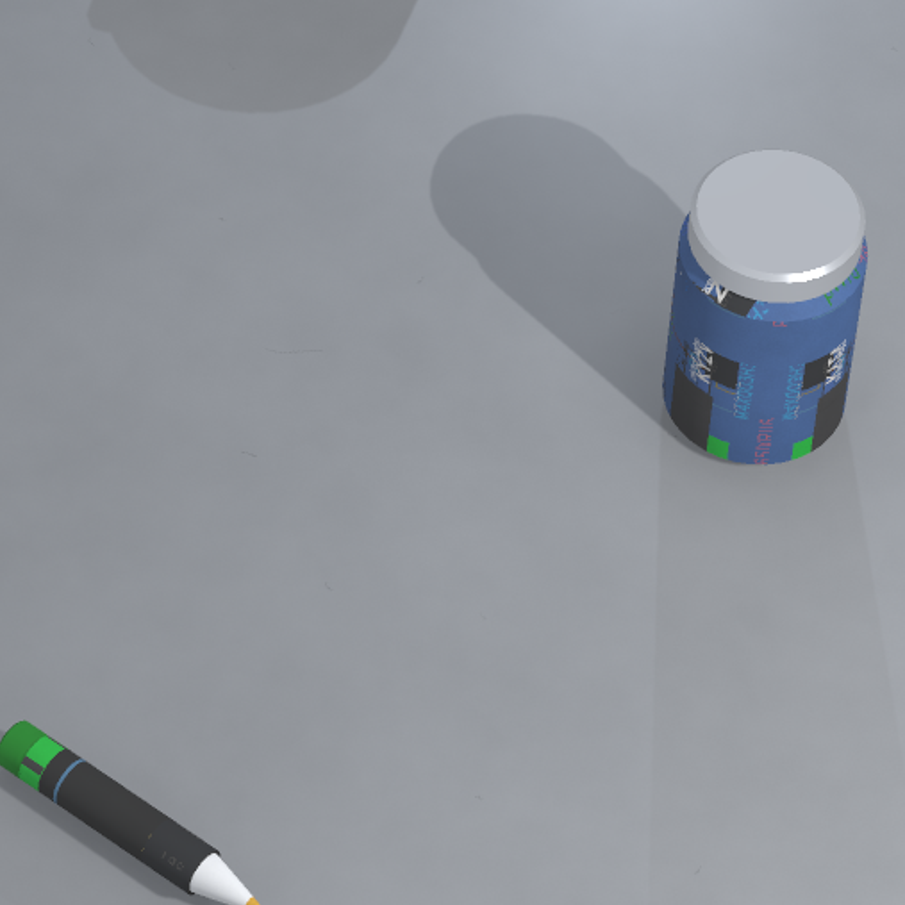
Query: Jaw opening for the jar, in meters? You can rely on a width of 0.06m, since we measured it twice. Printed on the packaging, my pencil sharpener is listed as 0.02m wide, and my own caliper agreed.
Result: 0.06
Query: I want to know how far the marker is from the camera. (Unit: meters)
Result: 1.7
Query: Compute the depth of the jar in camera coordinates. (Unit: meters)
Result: 1.75
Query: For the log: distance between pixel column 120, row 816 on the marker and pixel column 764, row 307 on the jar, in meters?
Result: 0.26
